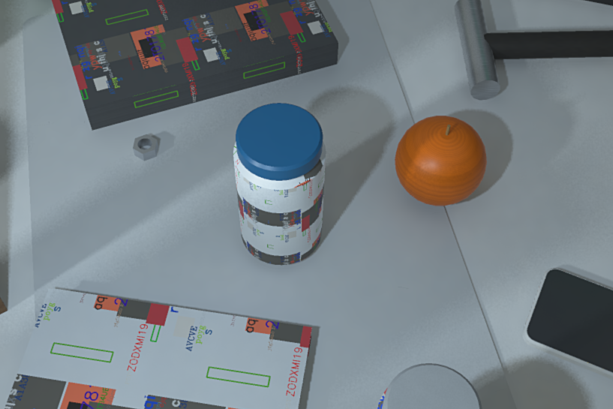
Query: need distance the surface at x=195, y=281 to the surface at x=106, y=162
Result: 14.7 cm
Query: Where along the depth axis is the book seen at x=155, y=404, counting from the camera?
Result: 58.4 cm
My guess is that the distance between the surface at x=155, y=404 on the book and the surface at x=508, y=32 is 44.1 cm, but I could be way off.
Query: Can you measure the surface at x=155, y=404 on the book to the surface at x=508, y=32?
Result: 47.4 cm
